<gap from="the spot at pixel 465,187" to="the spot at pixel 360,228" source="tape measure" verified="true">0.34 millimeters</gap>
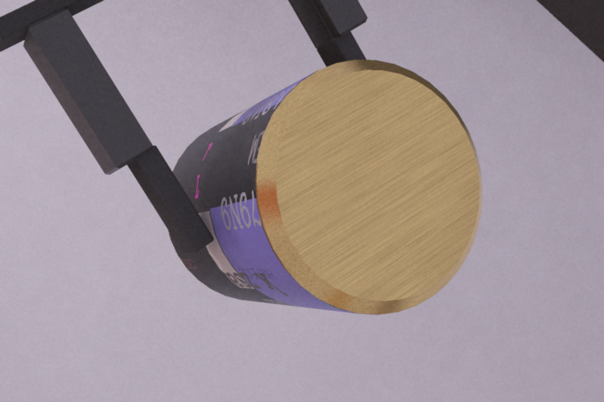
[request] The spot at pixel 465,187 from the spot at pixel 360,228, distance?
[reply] 0.34 millimeters can't be right. It looks like about 38 millimeters.
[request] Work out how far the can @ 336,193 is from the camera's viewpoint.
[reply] 218 millimeters
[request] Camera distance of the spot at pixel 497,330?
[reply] 601 millimeters
